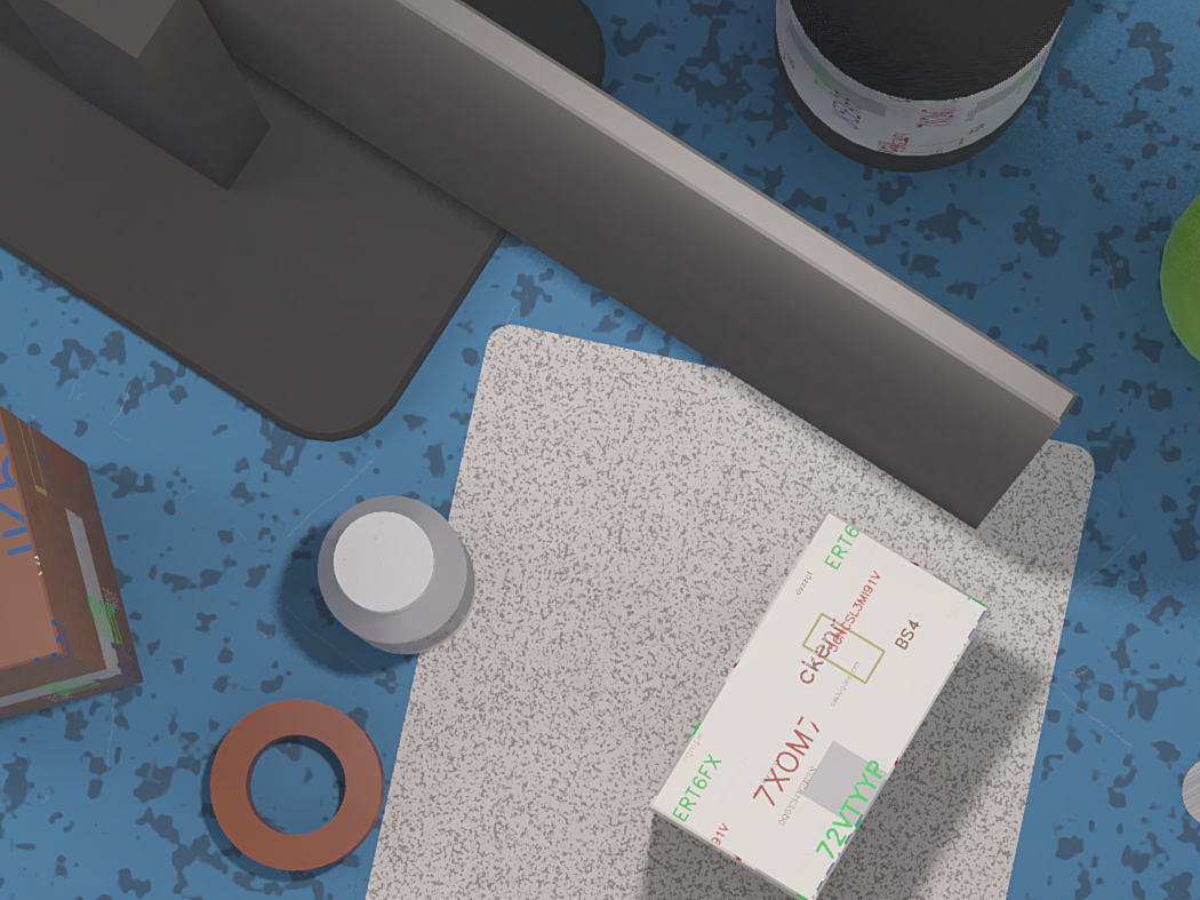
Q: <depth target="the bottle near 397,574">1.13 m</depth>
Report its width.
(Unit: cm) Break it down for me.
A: Depth ≈ 113.0 cm (your figure)
Opposite edges: (346, 626), (449, 524)
Span in pixels = sqrt((449 - 346)^2 + (626 - 524)^2) = 145 px
Focal length ≈ 5100 px
Physical span = depth * span in pixels / focal length = 113.0 * 145 / 5100 = 3.2 cm
